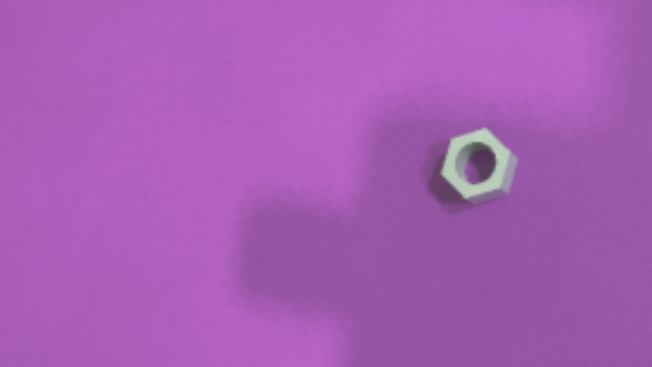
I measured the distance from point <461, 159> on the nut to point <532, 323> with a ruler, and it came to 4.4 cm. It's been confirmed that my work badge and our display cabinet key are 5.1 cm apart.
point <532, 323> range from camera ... 19.6 cm
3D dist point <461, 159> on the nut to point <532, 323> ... 4.4 cm
